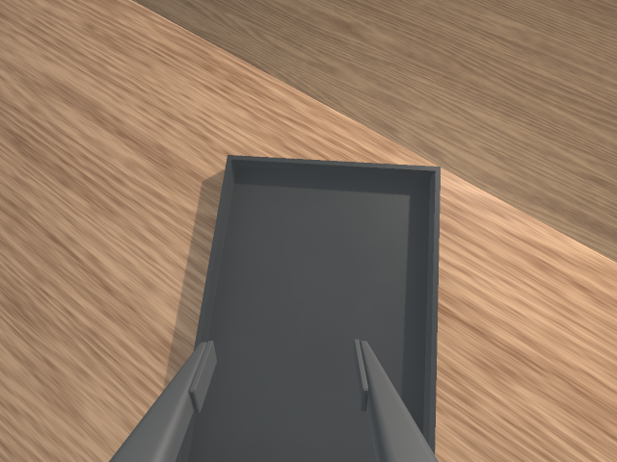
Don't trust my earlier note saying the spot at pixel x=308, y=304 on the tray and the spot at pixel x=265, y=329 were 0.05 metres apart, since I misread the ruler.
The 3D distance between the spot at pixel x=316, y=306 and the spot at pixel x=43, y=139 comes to 0.35 metres.
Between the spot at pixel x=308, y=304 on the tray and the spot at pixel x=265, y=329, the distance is 0.04 metres.
